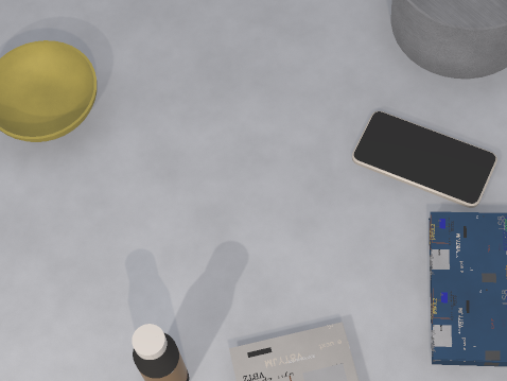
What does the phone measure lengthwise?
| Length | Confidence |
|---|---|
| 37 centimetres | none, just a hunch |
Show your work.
Distance ≈ 107.8 cm
Edge pixels: (361, 134), (487, 182)
Size in the image = √((487 - 361)² + (182 - 134)²) = 135 px
Focal length ≈ 990 px
Physical size = distance × size in the image / focal length = 107.8 × 135 / 990 = 14.7 cm
